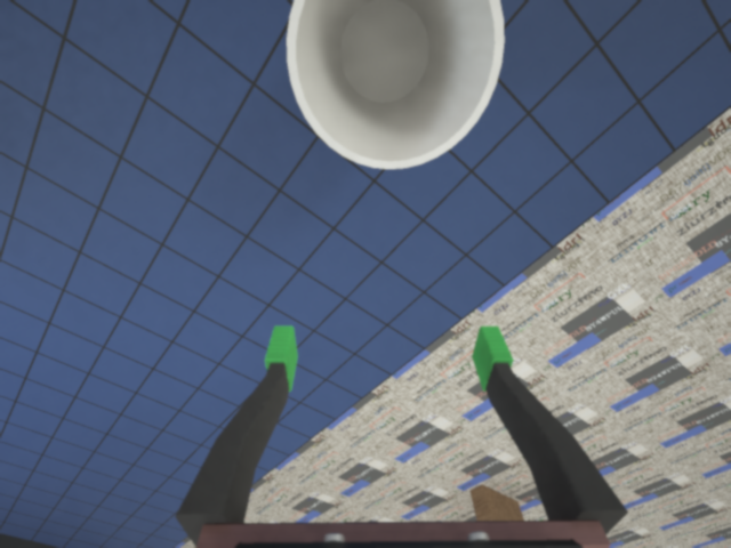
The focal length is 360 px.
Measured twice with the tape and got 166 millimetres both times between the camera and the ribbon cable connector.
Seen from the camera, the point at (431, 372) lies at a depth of 1255 millimetres.
